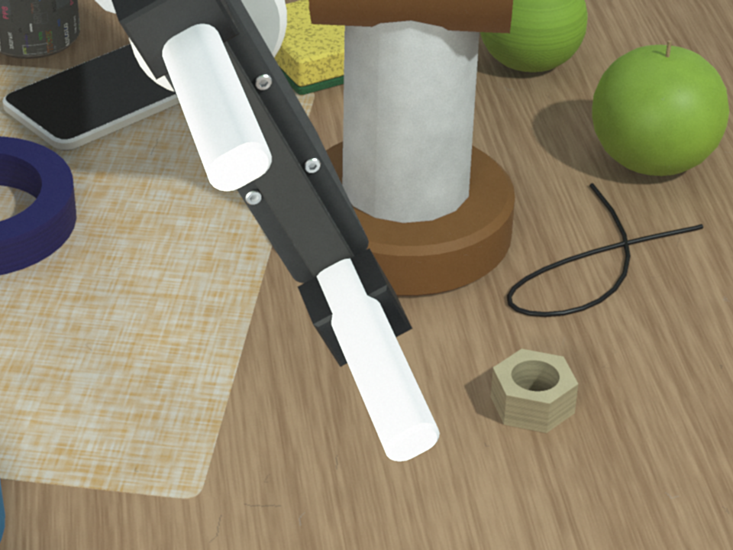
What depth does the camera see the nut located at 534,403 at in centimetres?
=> 90.3 cm
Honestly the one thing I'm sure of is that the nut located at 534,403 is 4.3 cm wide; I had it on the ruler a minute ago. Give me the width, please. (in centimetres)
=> 4.3 cm
